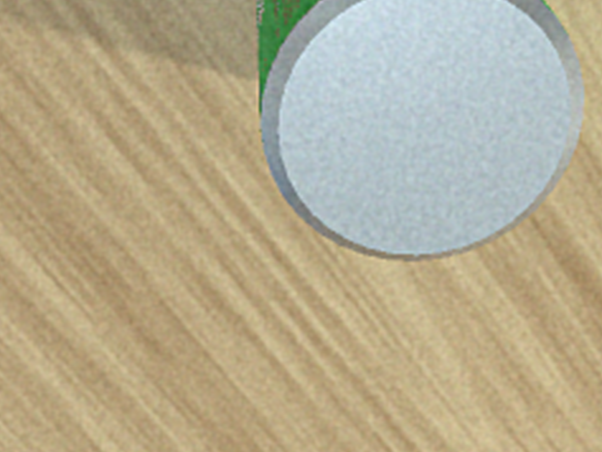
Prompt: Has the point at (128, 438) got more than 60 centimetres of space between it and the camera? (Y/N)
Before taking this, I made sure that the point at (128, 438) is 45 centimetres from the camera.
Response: N.

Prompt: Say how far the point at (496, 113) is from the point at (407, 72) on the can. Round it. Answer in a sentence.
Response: Taking depth into account, the point at (407, 72) on the can and the point at (496, 113) are 2 centimetres apart.

